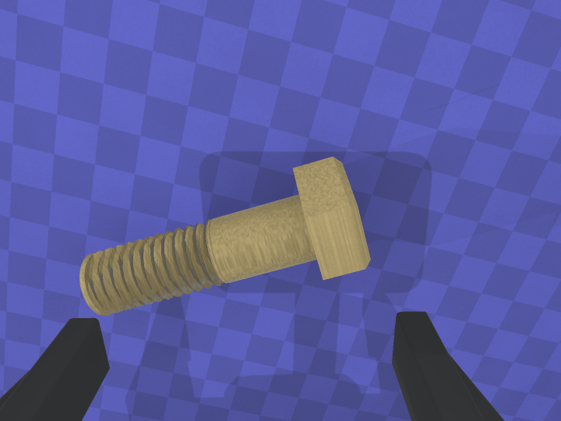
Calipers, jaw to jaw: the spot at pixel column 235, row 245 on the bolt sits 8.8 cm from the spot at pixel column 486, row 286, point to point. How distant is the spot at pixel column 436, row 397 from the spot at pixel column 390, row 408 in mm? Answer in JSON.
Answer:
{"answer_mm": 108}
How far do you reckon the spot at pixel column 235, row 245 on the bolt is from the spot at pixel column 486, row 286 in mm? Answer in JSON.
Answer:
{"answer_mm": 88}
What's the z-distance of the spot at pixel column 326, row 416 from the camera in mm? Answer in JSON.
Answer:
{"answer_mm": 157}
